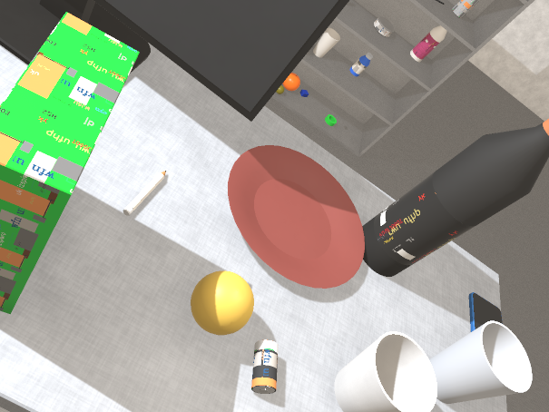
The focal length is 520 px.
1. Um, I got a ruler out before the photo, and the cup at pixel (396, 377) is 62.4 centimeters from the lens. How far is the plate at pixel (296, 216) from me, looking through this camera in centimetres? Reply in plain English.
The depth of the plate at pixel (296, 216) is 72.7cm.
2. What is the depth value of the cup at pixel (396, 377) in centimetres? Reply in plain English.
The range from the camera to the cup at pixel (396, 377) is 62.4cm.
